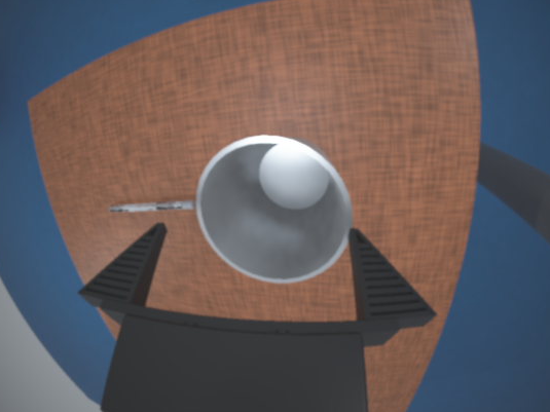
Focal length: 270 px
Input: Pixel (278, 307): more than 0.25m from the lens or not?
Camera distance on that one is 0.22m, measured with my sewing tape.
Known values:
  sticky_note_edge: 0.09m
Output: no
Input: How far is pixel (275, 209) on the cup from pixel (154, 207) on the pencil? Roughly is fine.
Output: about 0.1m
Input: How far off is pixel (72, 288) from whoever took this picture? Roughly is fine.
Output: about 1.28m
